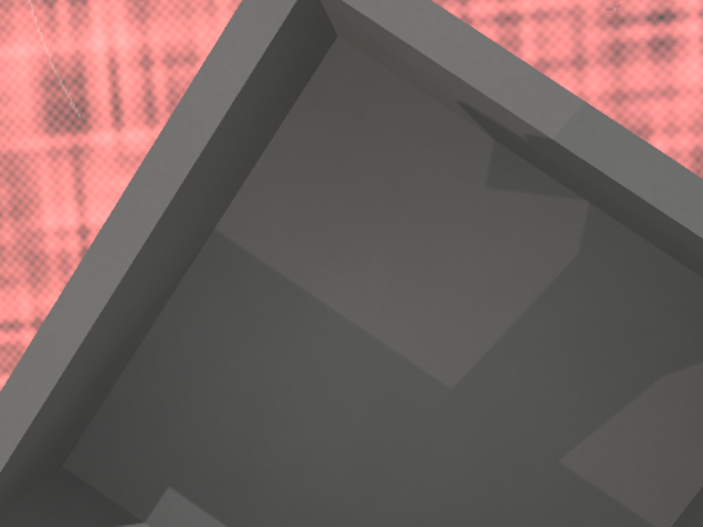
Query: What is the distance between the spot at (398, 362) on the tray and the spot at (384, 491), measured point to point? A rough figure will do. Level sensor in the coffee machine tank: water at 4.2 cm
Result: About 2 cm.
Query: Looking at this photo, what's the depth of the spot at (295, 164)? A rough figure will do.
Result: About 14 cm.
